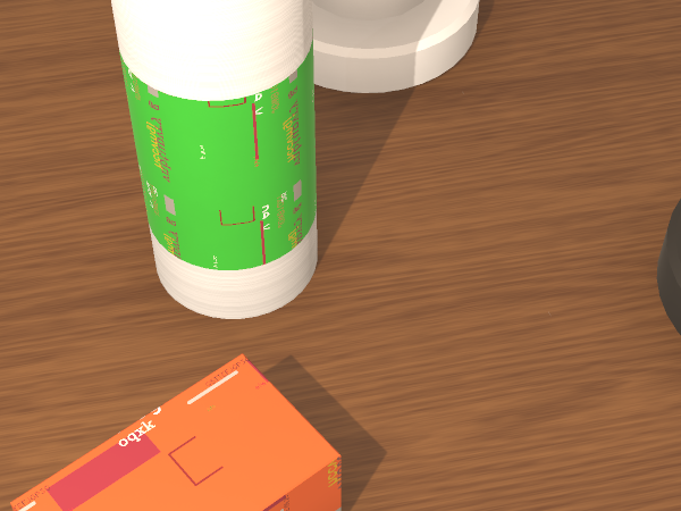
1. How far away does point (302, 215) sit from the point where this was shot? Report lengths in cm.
66.9 cm
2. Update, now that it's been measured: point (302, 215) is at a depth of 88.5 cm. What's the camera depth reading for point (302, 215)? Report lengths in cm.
88.5 cm
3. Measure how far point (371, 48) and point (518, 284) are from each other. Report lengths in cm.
22.7 cm
